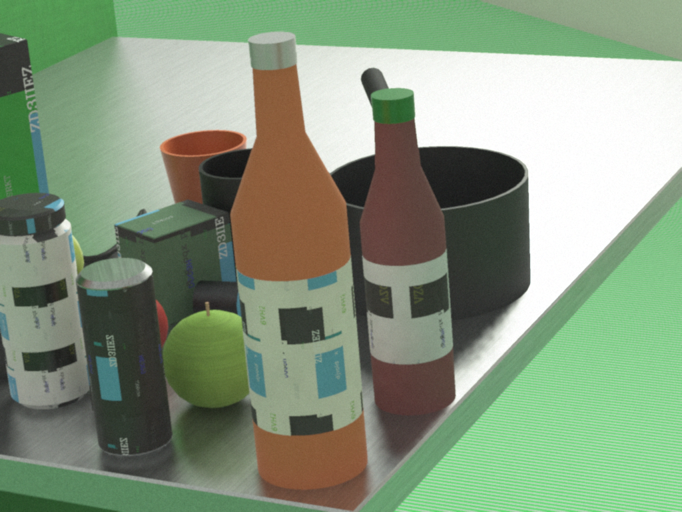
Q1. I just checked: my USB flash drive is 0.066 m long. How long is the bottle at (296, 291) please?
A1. roughly 0.31 m

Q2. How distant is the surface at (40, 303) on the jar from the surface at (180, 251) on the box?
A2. roughly 0.19 m

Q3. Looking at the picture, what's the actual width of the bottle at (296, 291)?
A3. roughly 0.07 m

